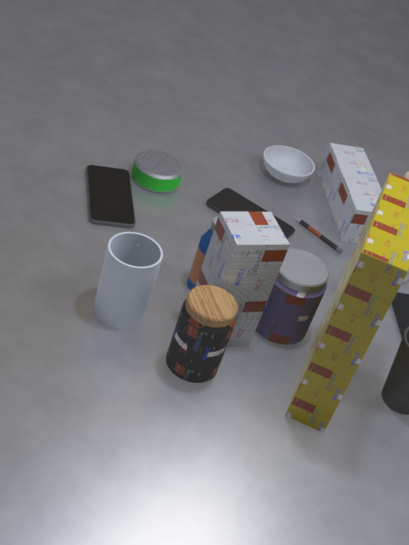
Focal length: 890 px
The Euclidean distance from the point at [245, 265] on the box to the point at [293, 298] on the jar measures 4.4 inches.
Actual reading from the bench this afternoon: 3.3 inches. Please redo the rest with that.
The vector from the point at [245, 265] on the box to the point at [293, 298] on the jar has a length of 3.3 inches.
